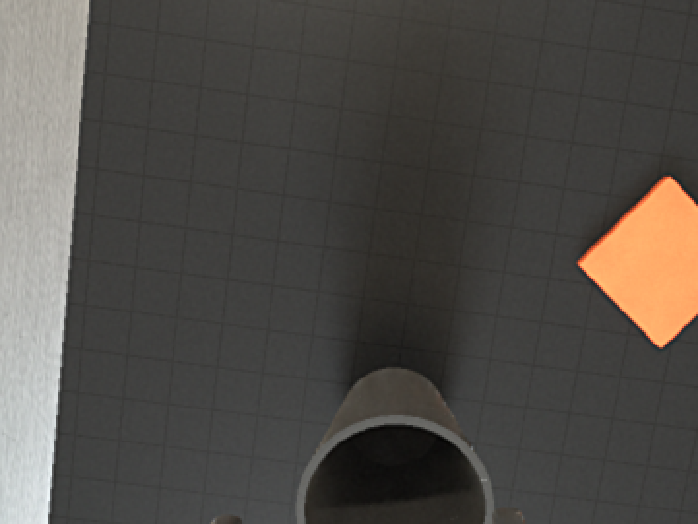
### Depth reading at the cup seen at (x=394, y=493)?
13.7 in

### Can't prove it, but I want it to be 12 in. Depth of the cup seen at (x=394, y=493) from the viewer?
13.7 in

